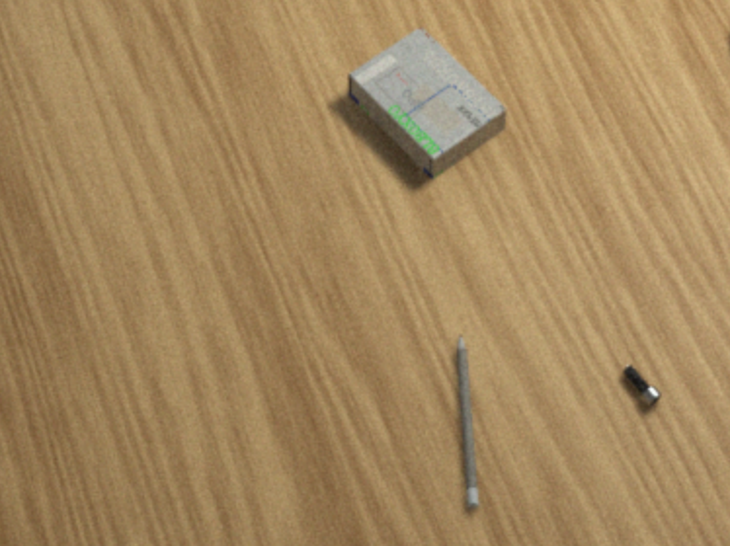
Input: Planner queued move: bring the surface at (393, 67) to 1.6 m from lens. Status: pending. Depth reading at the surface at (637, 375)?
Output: Approximately 1.184 m.
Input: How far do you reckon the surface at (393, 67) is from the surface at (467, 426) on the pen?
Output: Approximately 0.276 m.
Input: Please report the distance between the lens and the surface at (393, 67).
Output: Approximately 1.284 m.
